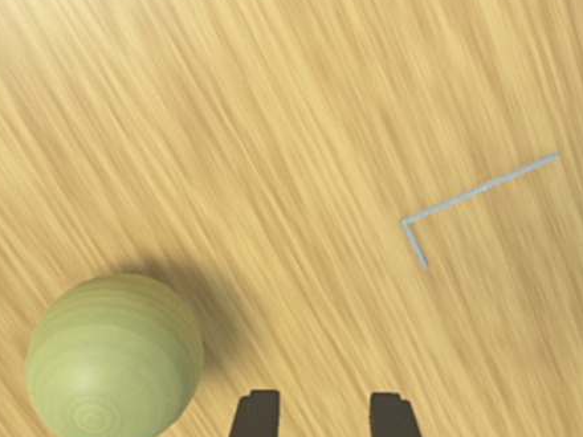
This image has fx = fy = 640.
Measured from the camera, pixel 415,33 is 24 cm away.
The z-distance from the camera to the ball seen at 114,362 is 23 cm.
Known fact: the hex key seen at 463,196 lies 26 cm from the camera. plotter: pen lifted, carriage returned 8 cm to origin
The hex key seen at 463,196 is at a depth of 26 cm.
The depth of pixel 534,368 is 30 cm.
